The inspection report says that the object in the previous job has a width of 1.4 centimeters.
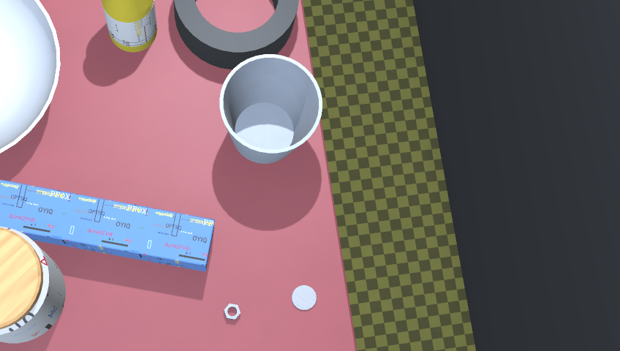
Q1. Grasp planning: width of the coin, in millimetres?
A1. approx. 21 mm

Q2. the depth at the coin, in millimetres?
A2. approx. 887 mm

